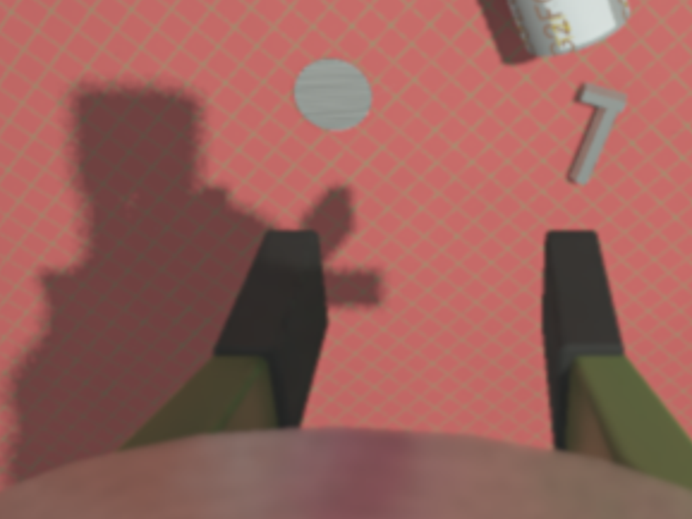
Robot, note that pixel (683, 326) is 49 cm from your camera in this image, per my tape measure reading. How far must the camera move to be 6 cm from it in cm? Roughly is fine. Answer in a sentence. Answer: It works out to 43 cm.
